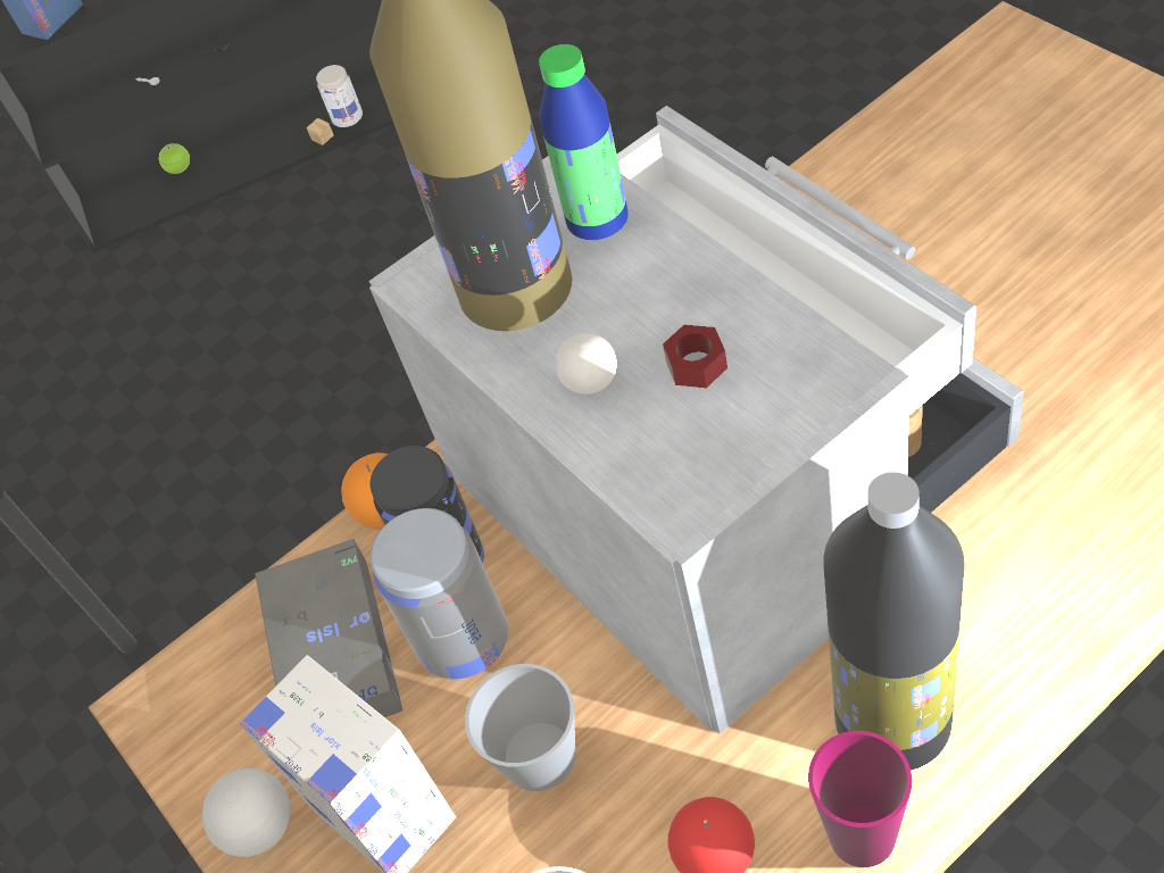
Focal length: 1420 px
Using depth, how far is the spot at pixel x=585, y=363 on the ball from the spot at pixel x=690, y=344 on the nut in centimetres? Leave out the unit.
8.1

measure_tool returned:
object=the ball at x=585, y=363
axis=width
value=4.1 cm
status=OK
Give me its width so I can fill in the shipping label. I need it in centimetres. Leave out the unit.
4.1

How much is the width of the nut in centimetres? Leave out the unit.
4

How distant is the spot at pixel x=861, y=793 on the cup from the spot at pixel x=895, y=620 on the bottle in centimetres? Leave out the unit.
21.3

